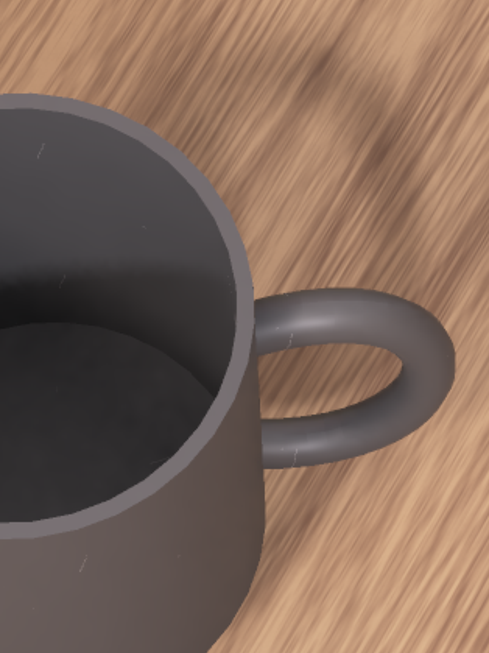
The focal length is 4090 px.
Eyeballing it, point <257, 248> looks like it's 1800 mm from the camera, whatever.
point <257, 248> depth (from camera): 826 mm
